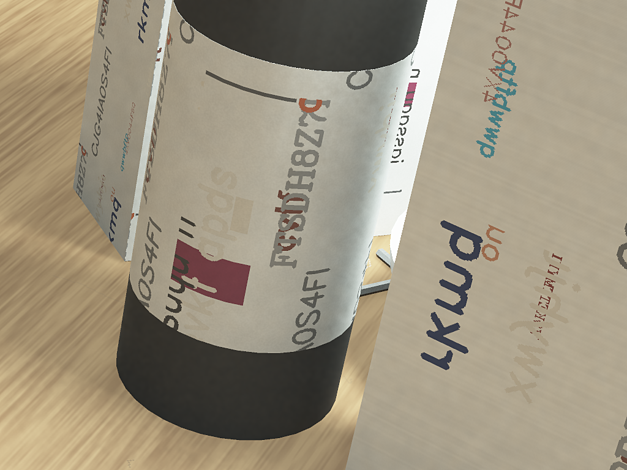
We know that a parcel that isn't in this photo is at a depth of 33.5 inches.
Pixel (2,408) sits 27.8 inches from the camera.
